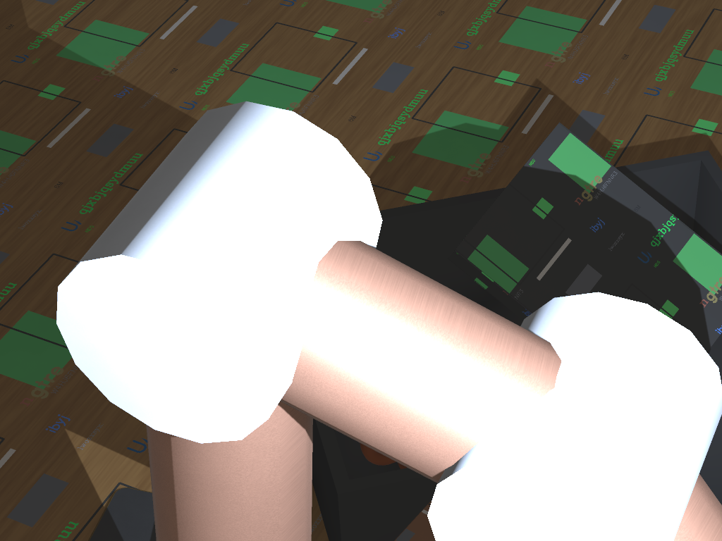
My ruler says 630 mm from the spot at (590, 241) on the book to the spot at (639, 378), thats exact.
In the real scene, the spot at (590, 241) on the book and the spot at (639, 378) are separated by 630 mm, point to point.
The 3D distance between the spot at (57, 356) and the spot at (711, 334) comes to 569 mm.
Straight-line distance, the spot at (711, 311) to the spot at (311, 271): 712 mm.
